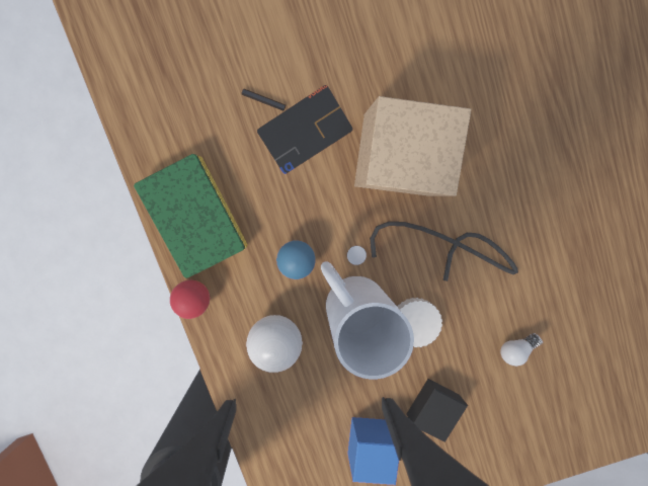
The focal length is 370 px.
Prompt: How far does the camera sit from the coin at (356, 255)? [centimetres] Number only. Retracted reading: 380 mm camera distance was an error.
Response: 40.1

